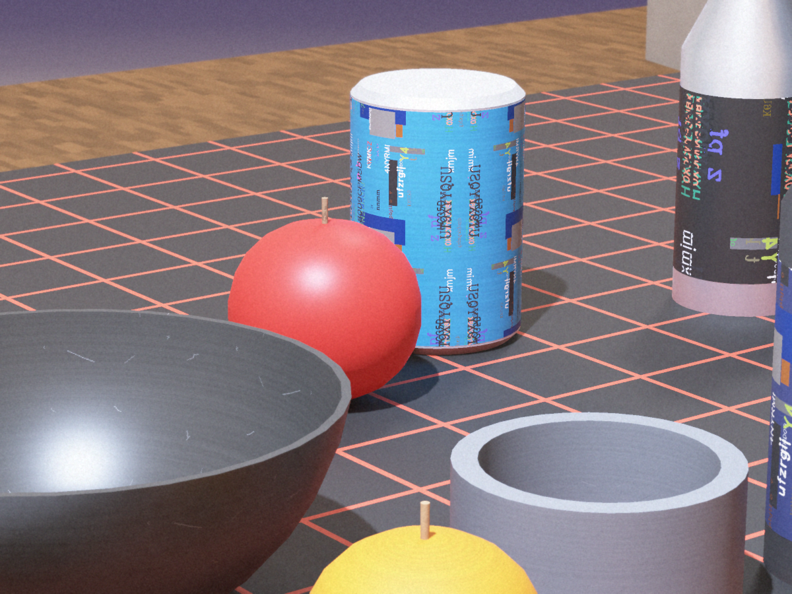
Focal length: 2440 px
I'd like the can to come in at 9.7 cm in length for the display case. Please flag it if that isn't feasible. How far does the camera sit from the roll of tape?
About 71.9 cm
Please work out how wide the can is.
About 7.3 cm
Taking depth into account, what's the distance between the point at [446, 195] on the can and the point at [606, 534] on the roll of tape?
About 31 cm
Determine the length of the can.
About 12.5 cm
